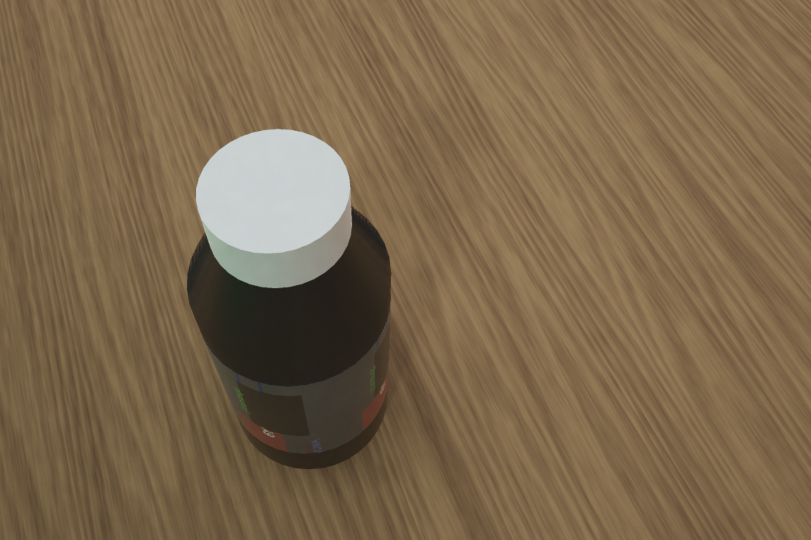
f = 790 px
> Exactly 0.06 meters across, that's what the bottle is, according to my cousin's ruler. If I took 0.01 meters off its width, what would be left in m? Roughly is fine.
0.05 meters
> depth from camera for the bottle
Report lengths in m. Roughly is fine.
About 0.21 meters
